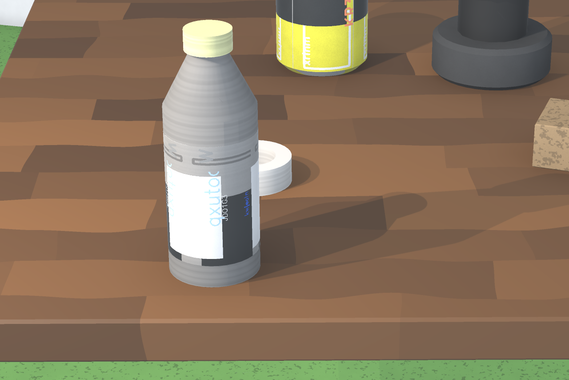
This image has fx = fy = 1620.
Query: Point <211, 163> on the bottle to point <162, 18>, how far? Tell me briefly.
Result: Close to 0.52 meters.
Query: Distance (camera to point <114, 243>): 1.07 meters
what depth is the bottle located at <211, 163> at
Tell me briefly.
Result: The depth is 0.98 meters.
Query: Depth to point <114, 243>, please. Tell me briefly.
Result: 1.07 meters from the camera.
